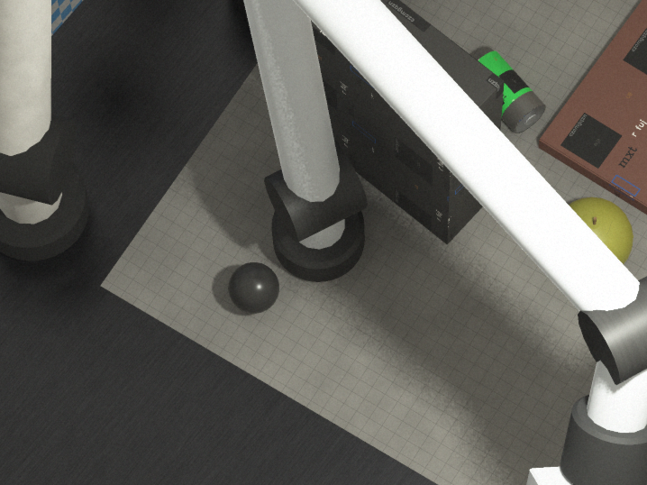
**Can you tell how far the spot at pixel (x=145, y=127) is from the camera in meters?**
2.32 m

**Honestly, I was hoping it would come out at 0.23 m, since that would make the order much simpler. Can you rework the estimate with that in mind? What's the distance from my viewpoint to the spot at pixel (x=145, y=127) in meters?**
2.32 m

